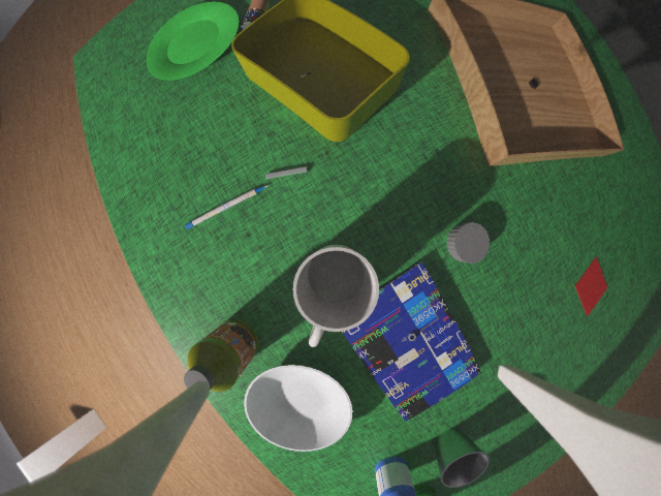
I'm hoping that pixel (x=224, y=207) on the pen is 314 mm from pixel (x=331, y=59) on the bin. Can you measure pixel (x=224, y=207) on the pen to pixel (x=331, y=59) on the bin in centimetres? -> About 26.5 cm.
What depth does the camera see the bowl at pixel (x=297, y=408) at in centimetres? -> About 37.3 cm.
